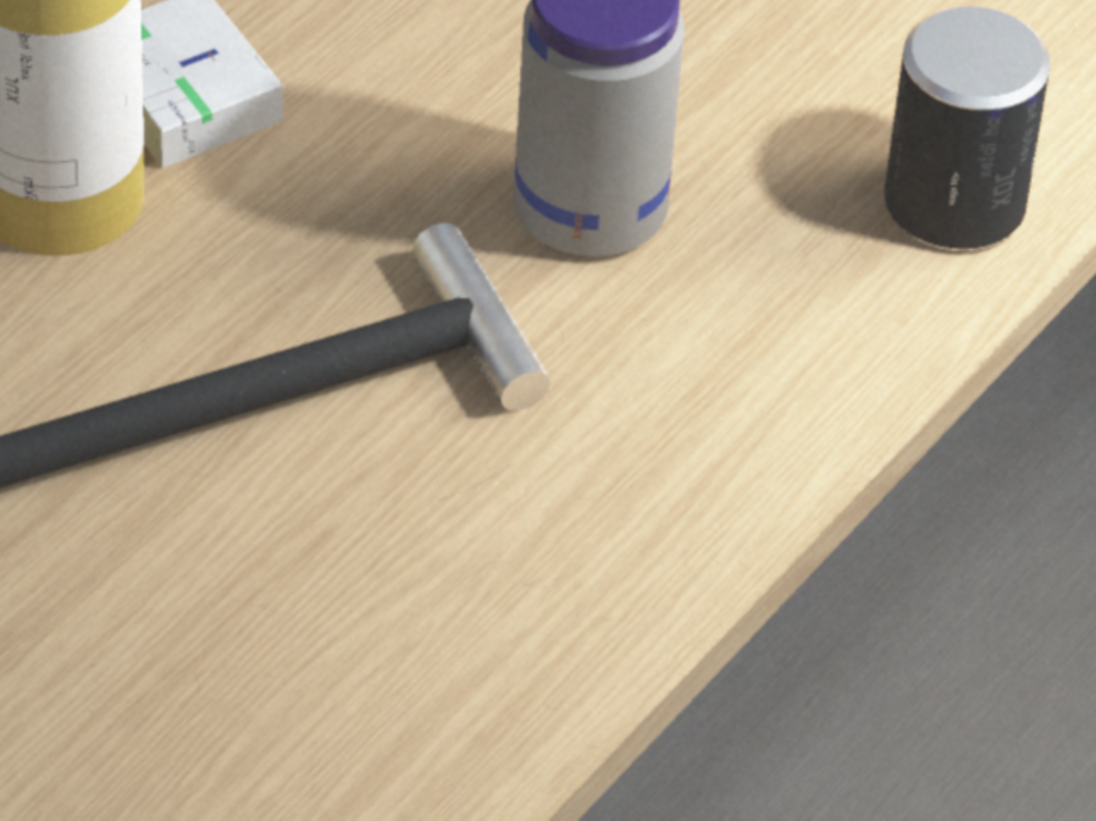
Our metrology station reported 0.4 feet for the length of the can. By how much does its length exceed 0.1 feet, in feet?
That comes to 0.3 feet.
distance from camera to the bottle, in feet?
The depth is 7.3 feet.
